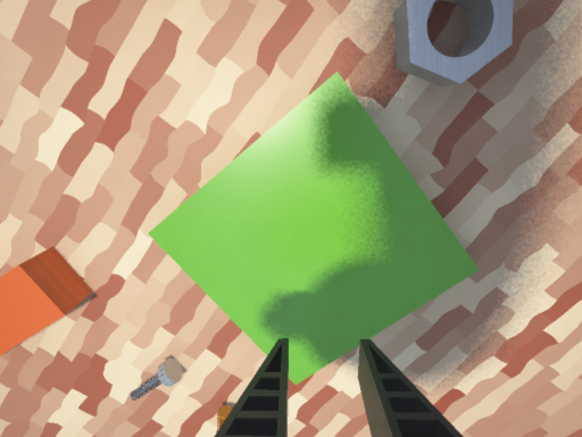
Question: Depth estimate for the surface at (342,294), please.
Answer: 14.7 centimetres, roughly.

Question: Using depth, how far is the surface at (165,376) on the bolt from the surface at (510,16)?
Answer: That's roughly 19.6 centimetres.

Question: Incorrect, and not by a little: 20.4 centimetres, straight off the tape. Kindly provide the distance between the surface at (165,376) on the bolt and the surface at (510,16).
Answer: You said it's 20.4 centimetres.

